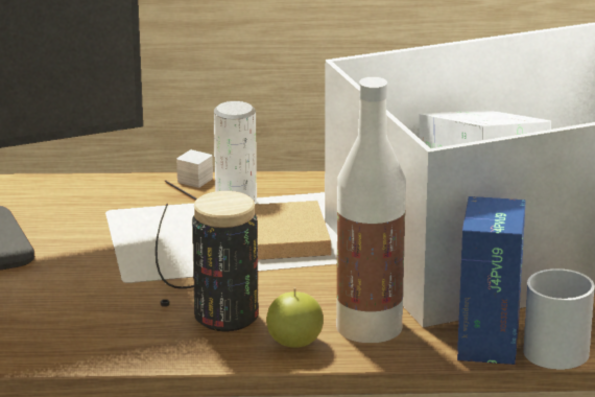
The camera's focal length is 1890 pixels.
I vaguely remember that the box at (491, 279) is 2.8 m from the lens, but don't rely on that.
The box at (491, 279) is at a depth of 2 m.
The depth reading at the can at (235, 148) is 2.4 m.
